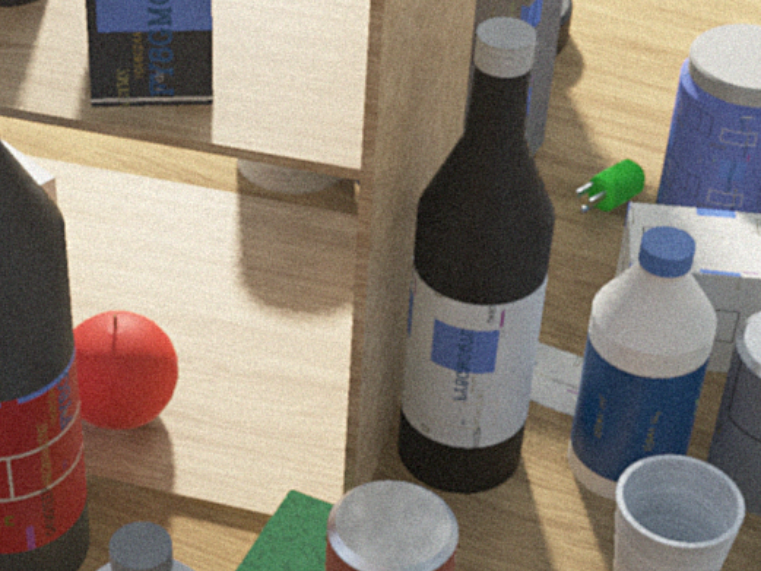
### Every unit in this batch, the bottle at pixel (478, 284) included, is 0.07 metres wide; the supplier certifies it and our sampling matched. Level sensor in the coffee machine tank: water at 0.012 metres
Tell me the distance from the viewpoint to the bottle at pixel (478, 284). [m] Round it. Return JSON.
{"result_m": 0.93}

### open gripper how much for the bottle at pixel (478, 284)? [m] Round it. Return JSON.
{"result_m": 0.07}

